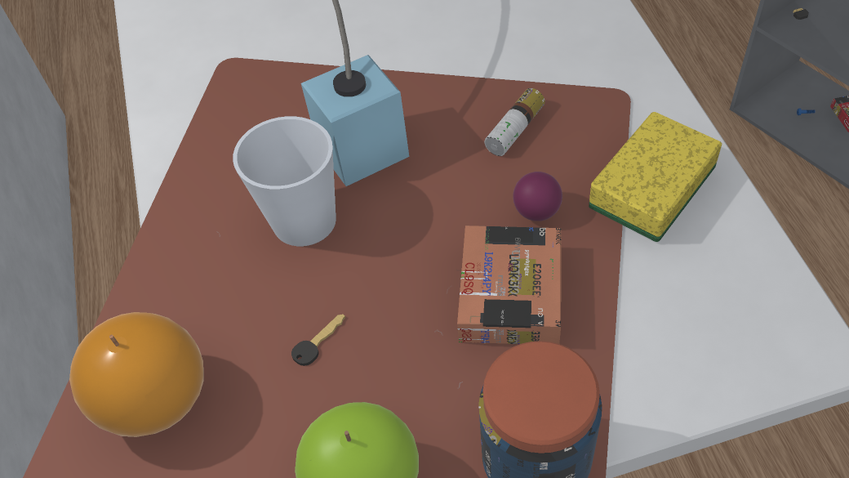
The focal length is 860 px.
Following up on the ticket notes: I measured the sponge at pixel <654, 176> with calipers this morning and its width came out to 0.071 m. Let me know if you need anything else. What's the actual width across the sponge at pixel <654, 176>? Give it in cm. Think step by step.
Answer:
Real size: about 7.1 cm (from the question)
No estimate is needed, so the answer is 7.1 cm.
